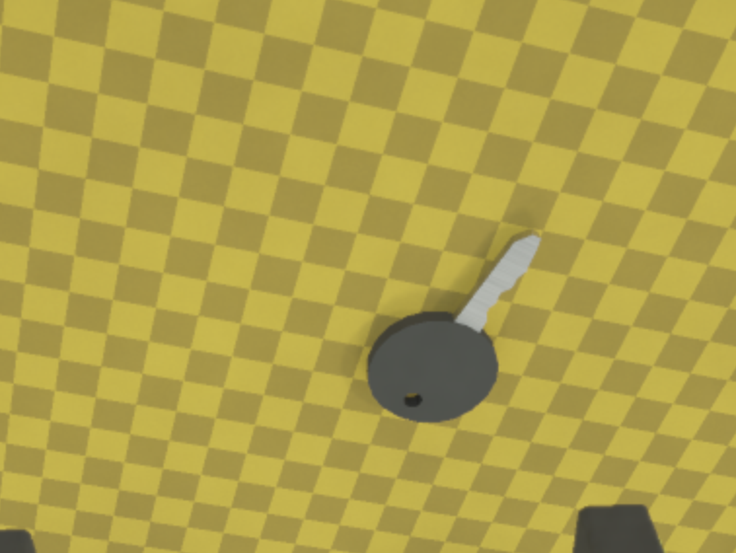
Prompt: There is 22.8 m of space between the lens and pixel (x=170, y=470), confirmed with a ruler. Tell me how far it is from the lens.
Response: Roughly 22.8cm. The 22.8 m figure must have the wrong number or unit.

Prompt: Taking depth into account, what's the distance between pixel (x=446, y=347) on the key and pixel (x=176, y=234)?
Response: About 6cm.

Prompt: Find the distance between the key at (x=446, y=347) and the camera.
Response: About 21cm.

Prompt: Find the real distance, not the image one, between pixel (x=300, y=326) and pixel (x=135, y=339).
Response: About 3.4cm.

